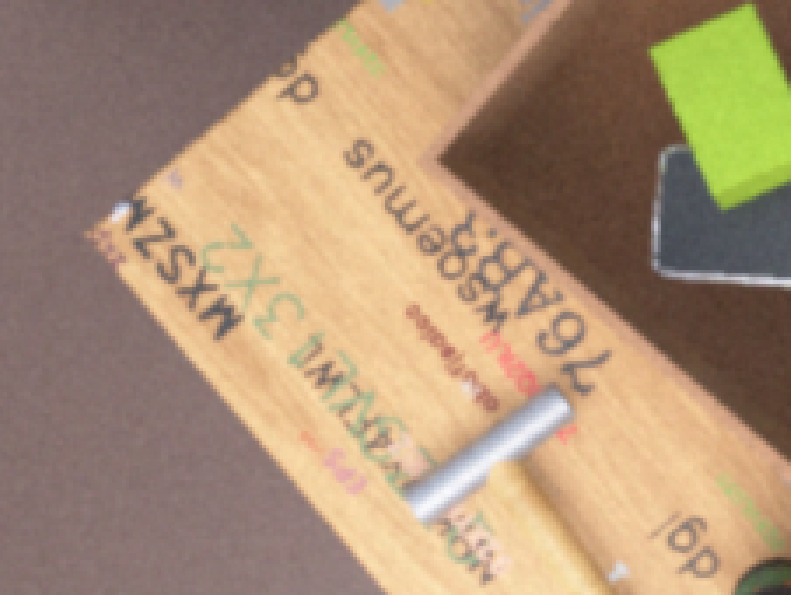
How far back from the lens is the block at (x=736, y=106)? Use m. 1.52
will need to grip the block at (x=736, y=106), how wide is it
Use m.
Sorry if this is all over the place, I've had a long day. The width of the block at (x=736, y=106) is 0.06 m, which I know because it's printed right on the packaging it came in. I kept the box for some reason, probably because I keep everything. 0.06
